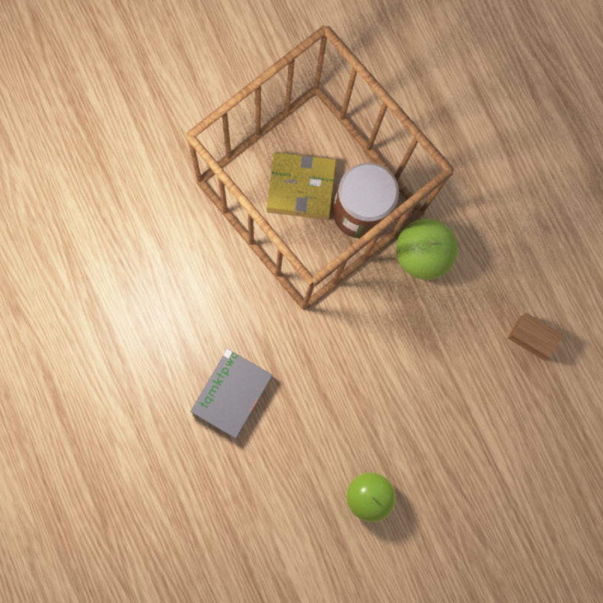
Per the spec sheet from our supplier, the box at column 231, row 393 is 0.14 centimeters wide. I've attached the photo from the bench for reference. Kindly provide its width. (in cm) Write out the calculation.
0.14 centimeters can't be right, so I'll go by the picture.
Distance from the camera ≈ 123.4 cm
Endpoints: (209, 380), (254, 406)
Size in the image = √((254 - 209)² + (406 - 380)²) = 52 px
Focal length ≈ 970 px
Real size = distance from the camera · size in the image / focal length = 123.4 · 52 / 970 = 6.6 cm
